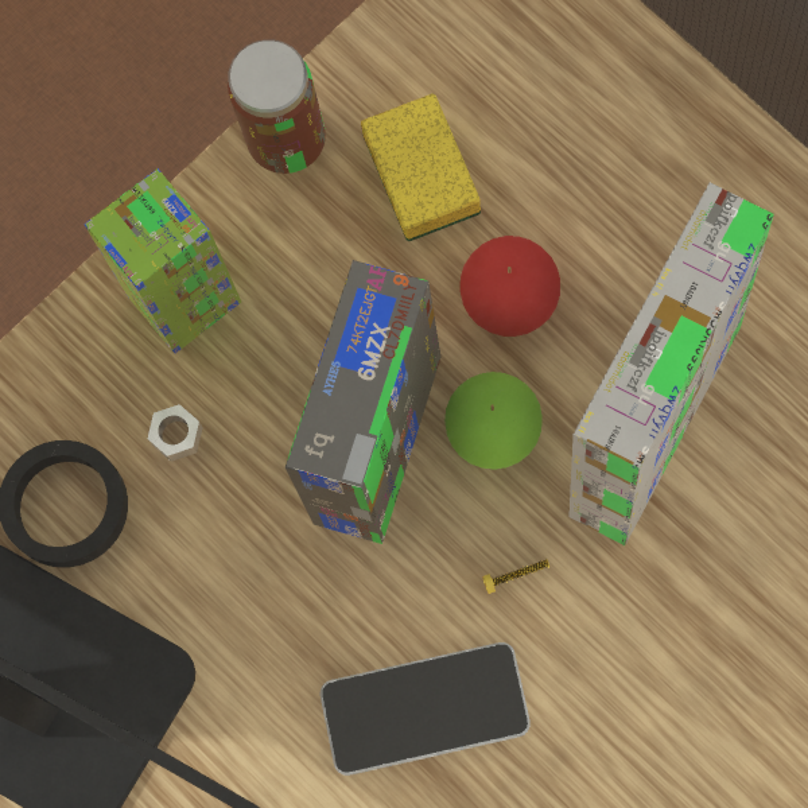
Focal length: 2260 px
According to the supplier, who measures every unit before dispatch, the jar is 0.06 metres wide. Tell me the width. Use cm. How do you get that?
Physical size ≈ 6.0 cm (your figure)
Answer: 6.0 cm
